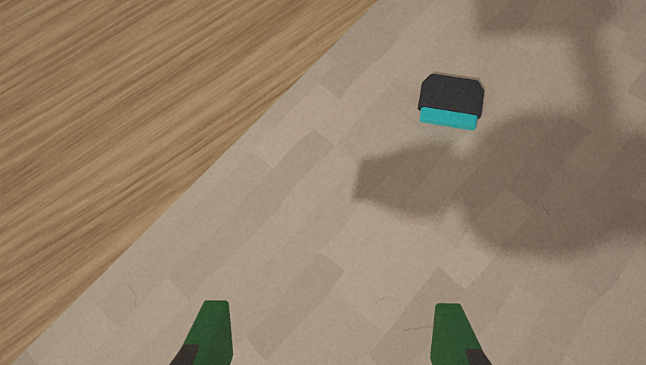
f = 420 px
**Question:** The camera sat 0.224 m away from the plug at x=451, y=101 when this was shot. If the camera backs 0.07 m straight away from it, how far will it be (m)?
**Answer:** 0.294 m

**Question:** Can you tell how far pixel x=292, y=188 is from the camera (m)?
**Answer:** about 0.223 m

